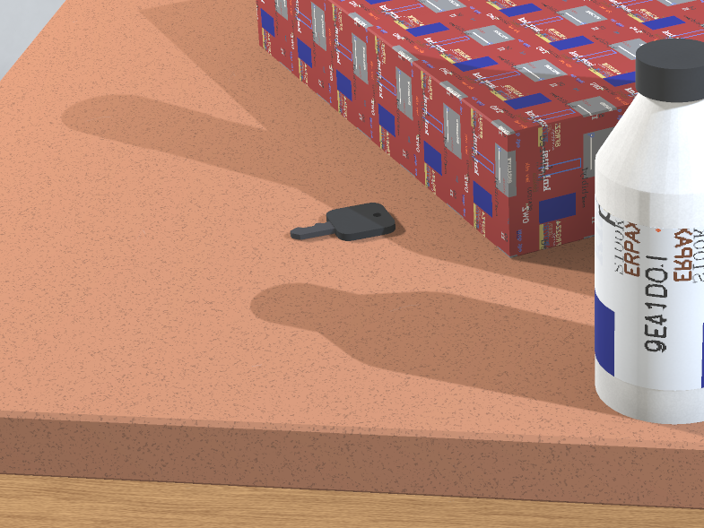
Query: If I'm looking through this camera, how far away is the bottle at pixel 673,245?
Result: Approximately 79.5 cm.
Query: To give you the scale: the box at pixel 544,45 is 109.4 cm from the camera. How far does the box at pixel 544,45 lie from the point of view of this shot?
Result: 109.4 cm from the camera.
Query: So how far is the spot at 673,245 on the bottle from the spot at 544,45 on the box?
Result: I get 26.2 cm.
